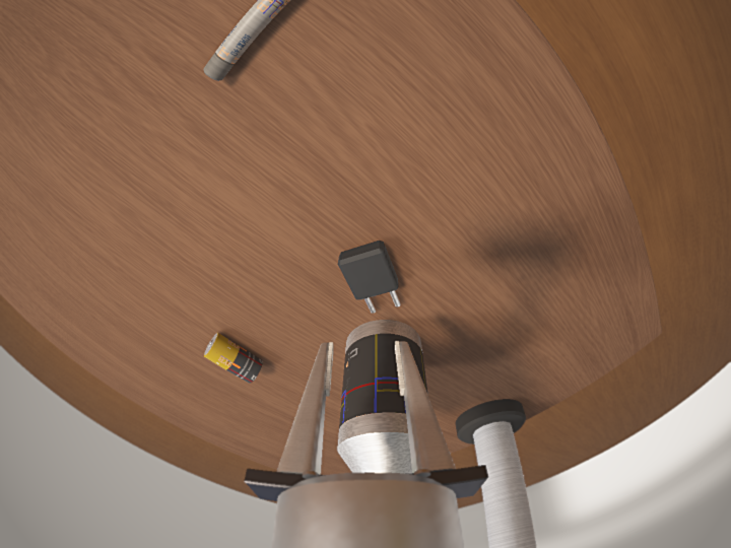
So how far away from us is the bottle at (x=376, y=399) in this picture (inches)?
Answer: around 7.5 inches
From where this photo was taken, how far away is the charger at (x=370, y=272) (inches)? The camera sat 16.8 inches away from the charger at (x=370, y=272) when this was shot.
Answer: 16.8 inches
